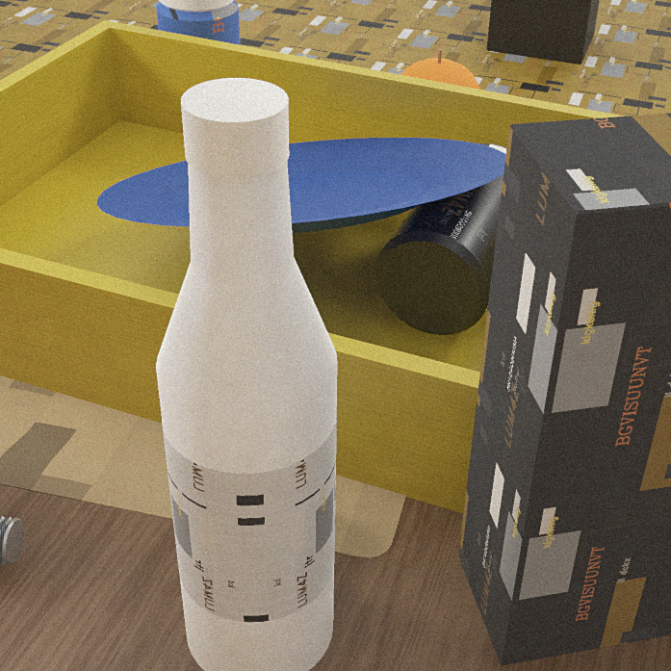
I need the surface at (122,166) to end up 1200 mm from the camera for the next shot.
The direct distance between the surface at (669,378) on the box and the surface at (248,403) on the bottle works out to 138 mm.
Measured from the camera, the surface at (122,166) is 754 mm away.
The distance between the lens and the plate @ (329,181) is 641 mm.
